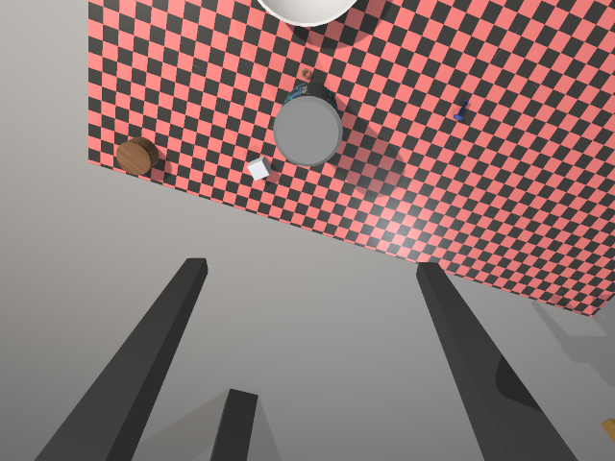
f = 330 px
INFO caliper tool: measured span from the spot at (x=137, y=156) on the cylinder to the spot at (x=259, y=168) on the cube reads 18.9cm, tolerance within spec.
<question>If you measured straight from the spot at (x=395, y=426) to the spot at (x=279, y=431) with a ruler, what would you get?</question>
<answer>98.7cm</answer>
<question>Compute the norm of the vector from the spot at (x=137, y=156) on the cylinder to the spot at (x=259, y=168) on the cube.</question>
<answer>18.9cm</answer>
